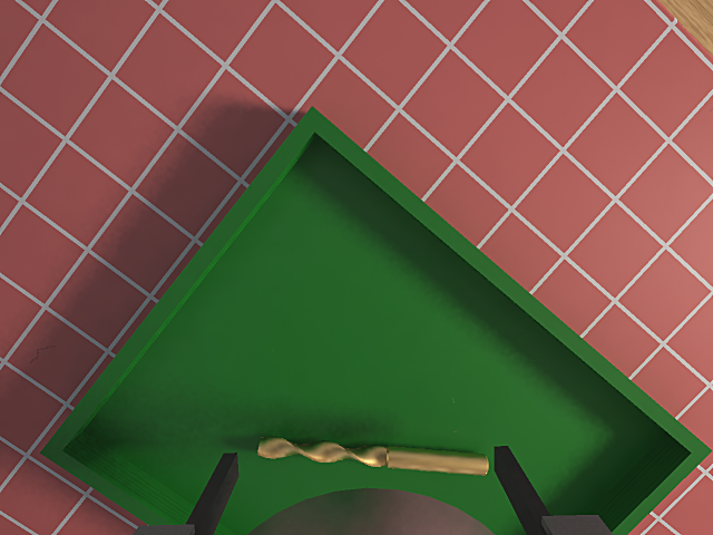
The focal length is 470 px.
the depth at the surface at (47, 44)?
15.8 centimetres

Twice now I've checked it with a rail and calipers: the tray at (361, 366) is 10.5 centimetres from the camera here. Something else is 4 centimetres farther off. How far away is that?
14.5 centimetres

